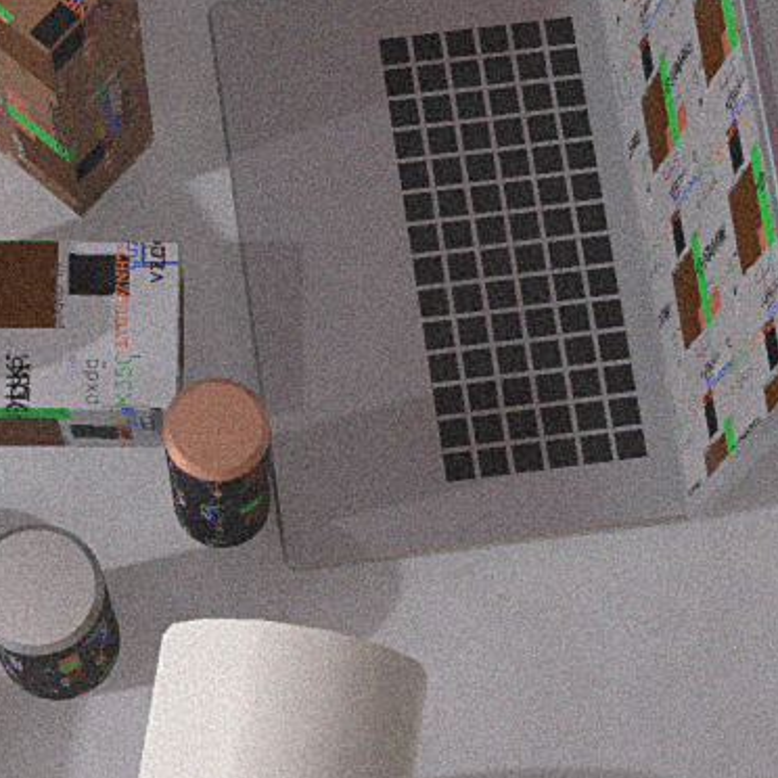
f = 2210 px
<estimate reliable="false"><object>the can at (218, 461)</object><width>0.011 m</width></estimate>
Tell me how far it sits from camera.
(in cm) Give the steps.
True size ≈ 5.1 cm
Opposite edges: (167, 465), (271, 460)
Size in the image = √((271 - 167)² + (465 - 460)²) = 104 px
Depth = focal length · true size / size in the image = 2210 · 5.1 / 104 = 108.4 cm
